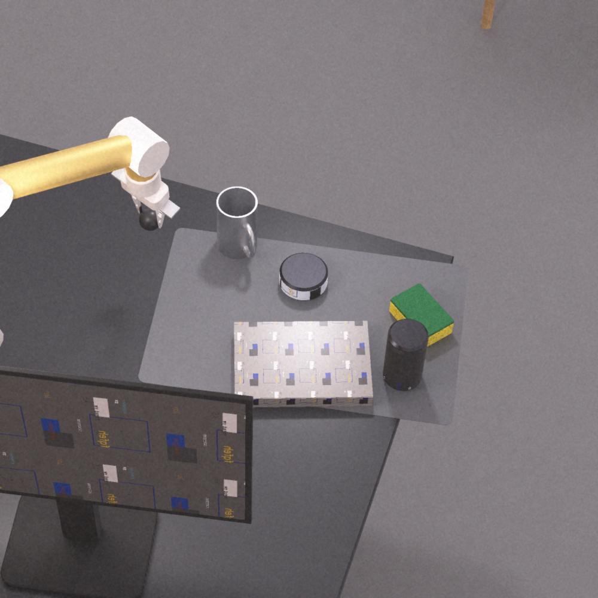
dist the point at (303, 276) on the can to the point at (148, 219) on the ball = 0.29 m
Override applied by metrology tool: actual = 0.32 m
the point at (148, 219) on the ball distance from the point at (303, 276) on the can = 0.32 m
